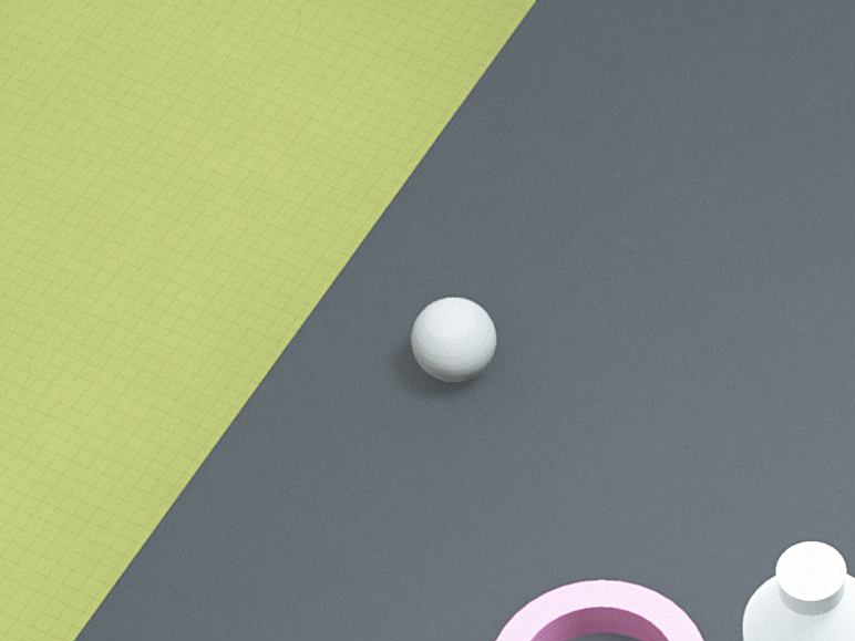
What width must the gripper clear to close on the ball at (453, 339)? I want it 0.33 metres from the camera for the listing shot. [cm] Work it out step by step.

Depth ≈ 168.6 cm
Edges: (411, 339), (495, 339)
Size in the image = 495 − 411 = 84 px
Focal length ≈ 3360 px
Real size = depth × size in the image / focal length = 168.6 × 84 / 3360 = 4.2 cm
